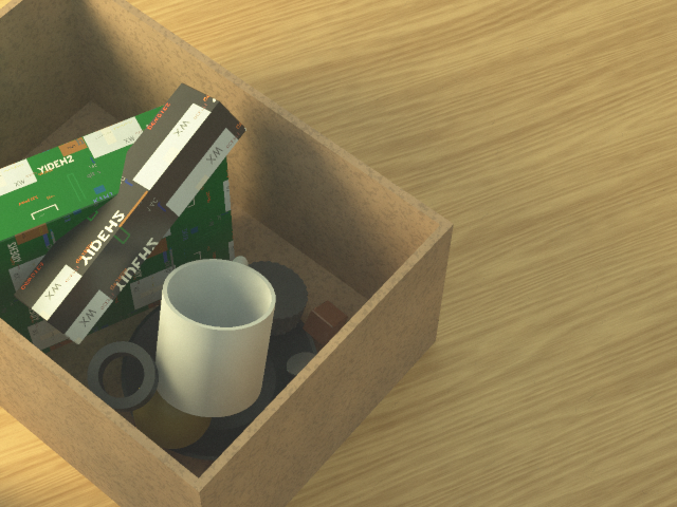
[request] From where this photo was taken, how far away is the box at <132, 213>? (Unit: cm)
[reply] 101.4
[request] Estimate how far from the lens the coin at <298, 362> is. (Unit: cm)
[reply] 112.5
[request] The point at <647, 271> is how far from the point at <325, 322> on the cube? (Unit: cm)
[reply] 27.7
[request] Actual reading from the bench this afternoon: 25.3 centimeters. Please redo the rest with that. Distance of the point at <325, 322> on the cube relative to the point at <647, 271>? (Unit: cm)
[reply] 25.3
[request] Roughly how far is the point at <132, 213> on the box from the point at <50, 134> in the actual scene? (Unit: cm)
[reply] 25.7
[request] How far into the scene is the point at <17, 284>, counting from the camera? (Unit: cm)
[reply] 96.9
